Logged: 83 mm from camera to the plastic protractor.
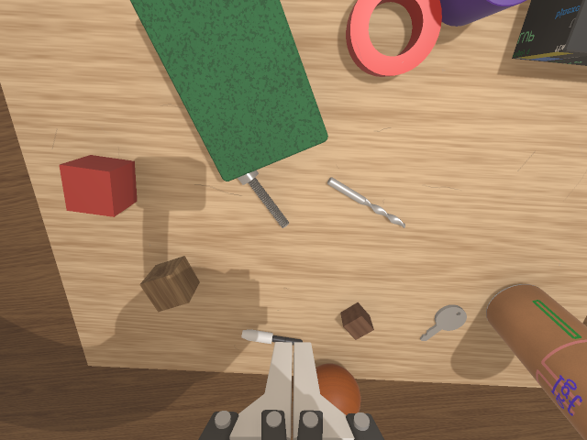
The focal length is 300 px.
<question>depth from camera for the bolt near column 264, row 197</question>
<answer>233 mm</answer>
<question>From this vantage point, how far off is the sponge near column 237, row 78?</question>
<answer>174 mm</answer>
